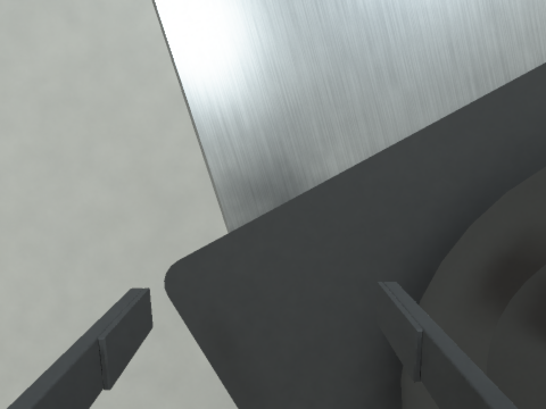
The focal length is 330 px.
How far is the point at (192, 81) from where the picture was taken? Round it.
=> 18 cm
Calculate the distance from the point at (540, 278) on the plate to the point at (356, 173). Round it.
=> 12 cm
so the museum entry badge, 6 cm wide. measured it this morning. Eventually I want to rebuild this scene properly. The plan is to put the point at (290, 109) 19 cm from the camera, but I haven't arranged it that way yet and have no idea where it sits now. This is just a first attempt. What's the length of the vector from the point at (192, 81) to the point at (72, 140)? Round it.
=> 76 cm
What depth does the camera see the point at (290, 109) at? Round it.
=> 18 cm
